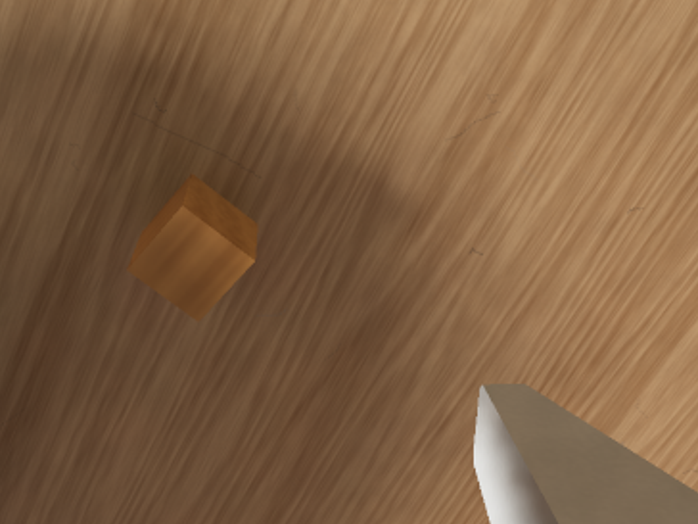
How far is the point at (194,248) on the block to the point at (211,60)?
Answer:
The segment joining the point at (194,248) on the block and the point at (211,60) has a length of 0.039 meters.
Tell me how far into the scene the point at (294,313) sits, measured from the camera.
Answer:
The distance from the camera to the point at (294,313) is 0.2 meters.
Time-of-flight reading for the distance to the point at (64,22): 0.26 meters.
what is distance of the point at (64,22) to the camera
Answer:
The distance between the lens and the point at (64,22) is 0.26 meters.
